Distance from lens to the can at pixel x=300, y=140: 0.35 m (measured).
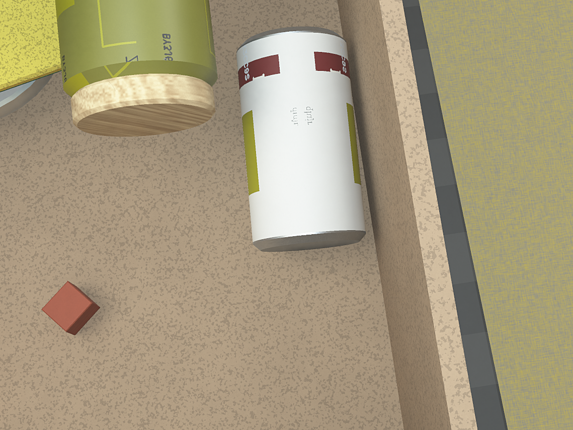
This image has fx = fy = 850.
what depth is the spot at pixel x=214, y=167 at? about 0.405 m
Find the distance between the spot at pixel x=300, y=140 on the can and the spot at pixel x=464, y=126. about 0.796 m
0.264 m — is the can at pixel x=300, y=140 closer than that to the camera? nope
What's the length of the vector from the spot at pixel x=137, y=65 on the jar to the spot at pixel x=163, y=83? about 0.011 m
